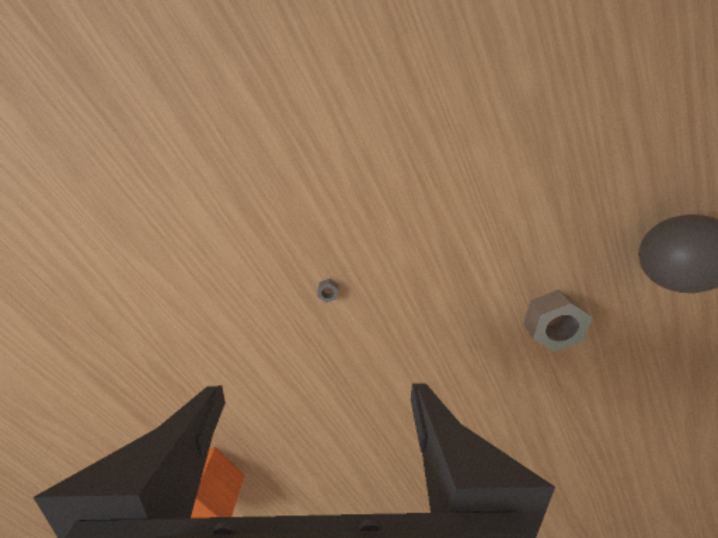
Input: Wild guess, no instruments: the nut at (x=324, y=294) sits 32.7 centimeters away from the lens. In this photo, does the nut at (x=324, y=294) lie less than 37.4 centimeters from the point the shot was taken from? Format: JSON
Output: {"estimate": true}
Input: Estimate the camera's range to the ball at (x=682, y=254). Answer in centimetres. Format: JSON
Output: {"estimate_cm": 18.7}
